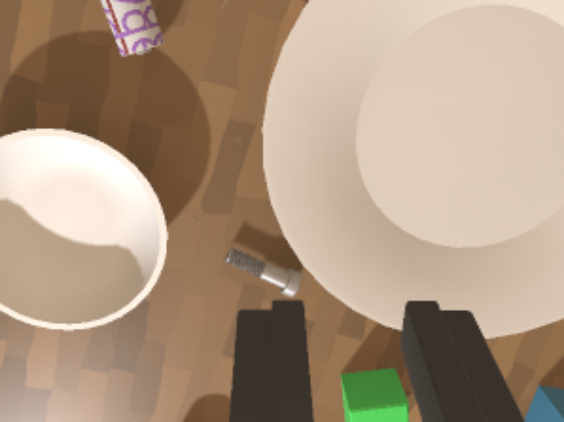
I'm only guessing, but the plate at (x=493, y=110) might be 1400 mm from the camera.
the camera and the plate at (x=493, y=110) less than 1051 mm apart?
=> yes
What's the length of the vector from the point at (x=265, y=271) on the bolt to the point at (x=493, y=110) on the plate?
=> Somewhere around 124 mm.
